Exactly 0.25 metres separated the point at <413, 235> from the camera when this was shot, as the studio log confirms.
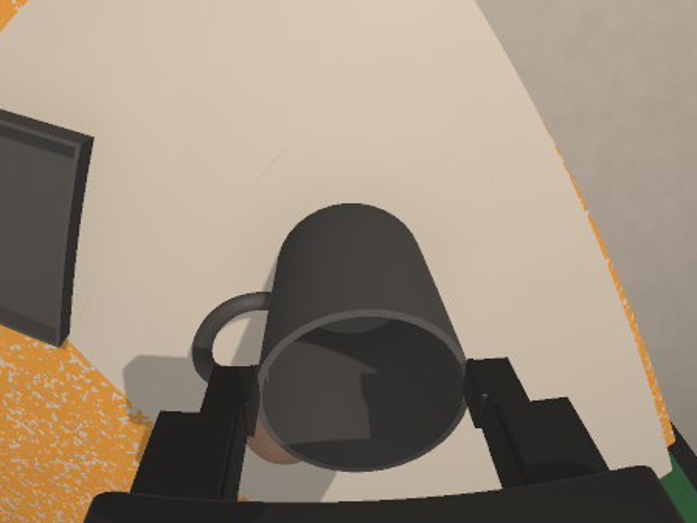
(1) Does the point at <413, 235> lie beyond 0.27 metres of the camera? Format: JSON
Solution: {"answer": false}
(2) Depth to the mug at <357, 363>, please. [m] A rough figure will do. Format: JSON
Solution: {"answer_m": 0.24}
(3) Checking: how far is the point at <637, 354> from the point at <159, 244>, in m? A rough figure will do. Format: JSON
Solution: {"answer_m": 0.31}
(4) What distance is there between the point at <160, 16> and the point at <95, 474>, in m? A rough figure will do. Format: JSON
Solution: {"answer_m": 0.32}
